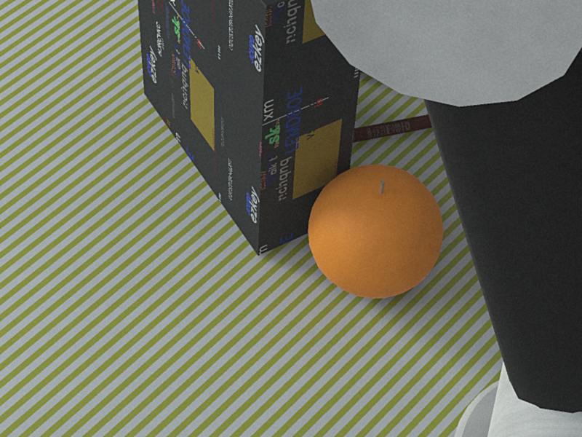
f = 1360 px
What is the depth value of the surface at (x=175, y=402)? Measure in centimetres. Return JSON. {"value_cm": 78.7}
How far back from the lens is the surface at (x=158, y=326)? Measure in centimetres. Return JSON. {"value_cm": 81.8}
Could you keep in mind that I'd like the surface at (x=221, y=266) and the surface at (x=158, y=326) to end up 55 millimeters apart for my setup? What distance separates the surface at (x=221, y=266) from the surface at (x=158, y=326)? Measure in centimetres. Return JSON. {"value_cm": 5.8}
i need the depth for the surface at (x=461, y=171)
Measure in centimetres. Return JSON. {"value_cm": 53.2}
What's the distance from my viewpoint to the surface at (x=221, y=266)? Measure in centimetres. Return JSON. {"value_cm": 84.7}
